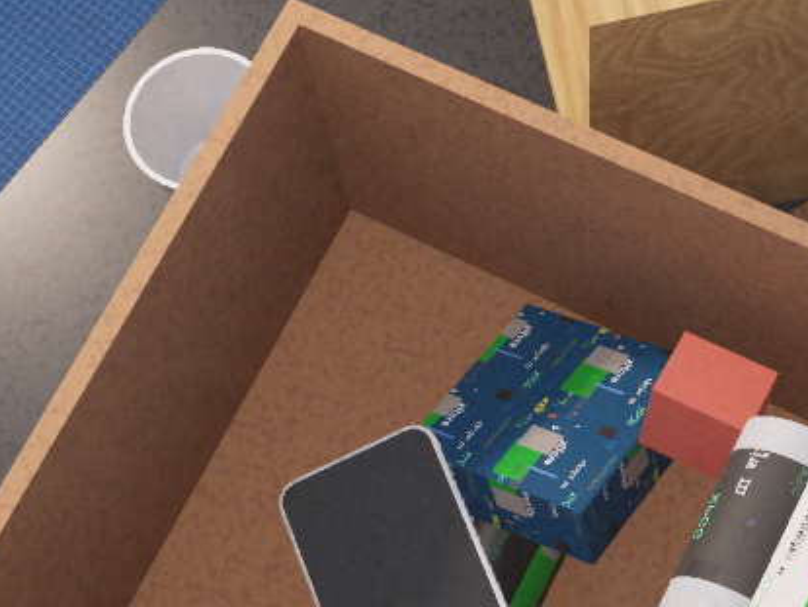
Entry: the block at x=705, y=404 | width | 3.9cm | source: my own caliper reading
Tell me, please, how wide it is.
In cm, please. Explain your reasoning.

Physical span ≈ 3.9 cm (your figure)
Answer: 3.9 cm
